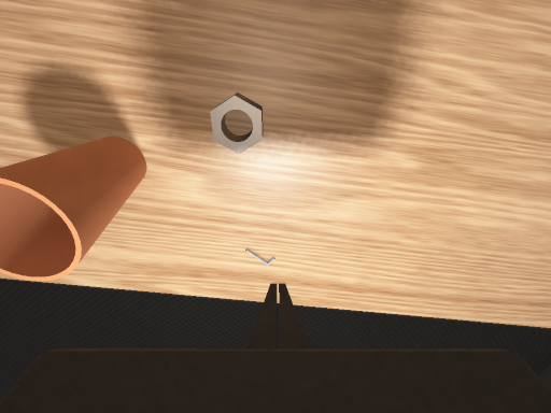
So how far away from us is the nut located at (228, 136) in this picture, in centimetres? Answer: about 21.8 cm
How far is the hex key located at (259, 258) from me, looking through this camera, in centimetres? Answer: about 29.3 cm
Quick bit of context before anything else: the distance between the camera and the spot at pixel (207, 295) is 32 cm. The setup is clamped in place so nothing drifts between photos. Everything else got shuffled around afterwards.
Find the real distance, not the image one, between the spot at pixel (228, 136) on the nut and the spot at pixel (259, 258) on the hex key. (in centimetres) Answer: about 13.6 cm
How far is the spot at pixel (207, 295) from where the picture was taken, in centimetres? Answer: 32 cm
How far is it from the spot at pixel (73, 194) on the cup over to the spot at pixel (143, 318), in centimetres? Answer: about 179.9 cm
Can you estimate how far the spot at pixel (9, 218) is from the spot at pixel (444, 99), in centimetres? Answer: about 31.9 cm
